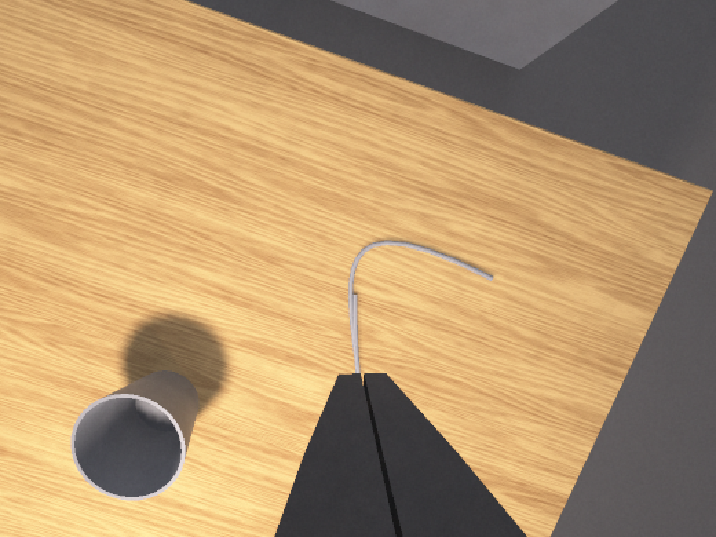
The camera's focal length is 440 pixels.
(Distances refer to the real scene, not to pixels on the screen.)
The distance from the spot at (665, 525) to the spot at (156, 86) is 1.67 metres.
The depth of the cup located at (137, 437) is 0.39 metres.
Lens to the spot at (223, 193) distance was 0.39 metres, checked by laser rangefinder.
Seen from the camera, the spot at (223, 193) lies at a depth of 0.39 metres.
